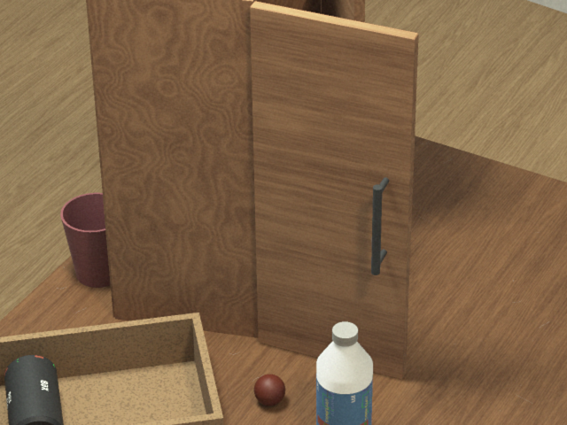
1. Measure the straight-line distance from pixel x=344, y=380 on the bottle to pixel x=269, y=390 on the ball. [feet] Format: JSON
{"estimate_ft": 0.5}
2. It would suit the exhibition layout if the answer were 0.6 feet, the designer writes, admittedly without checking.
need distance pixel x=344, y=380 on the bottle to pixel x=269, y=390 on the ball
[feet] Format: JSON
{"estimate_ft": 0.5}
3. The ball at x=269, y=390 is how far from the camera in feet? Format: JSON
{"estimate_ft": 7.6}
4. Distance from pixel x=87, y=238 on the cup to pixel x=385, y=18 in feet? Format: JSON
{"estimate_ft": 8.2}
